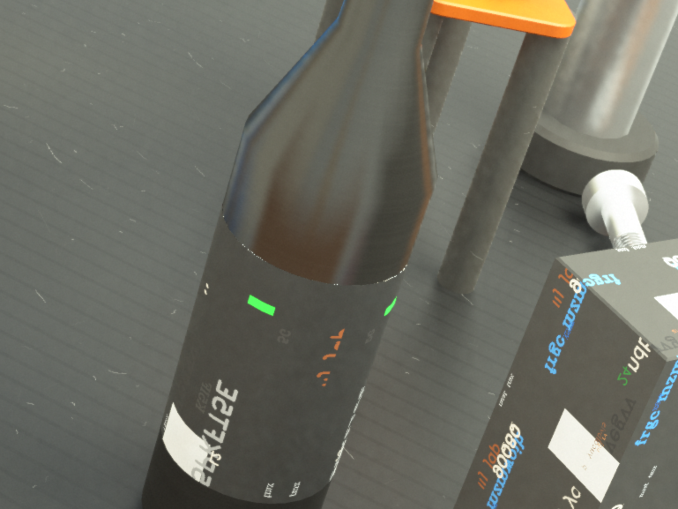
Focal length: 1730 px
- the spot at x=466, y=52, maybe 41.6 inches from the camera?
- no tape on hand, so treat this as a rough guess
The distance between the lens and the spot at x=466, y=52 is 48.3 inches.
